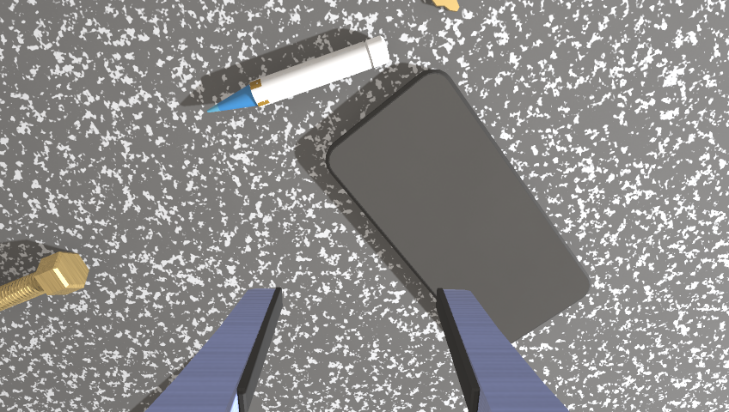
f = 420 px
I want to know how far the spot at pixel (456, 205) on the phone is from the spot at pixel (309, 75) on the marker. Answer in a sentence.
That's roughly 9.2 centimeters.
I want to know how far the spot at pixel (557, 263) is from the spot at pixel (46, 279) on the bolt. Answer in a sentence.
I get 25.1 centimeters.
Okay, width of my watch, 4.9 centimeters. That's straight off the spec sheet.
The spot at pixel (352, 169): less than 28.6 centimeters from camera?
Yep
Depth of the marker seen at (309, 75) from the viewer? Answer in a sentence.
The camera is 18.4 centimeters from the marker seen at (309, 75).
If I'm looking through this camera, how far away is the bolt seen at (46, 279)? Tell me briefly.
Estimated at 20.3 centimeters.
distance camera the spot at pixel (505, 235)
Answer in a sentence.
I'd estimate 21.2 centimeters.
